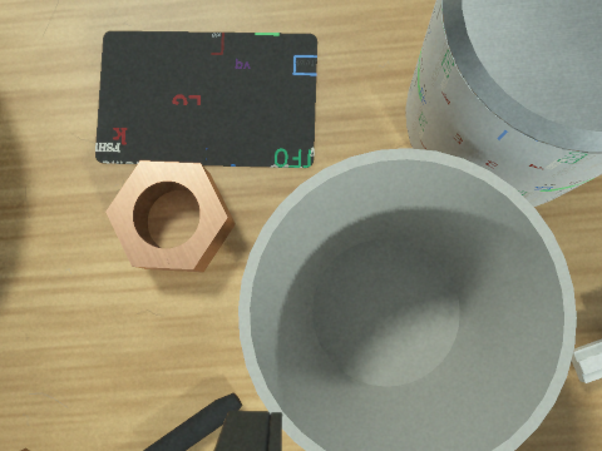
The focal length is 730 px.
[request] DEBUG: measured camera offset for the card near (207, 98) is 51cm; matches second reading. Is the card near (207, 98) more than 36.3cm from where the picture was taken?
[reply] Yep.
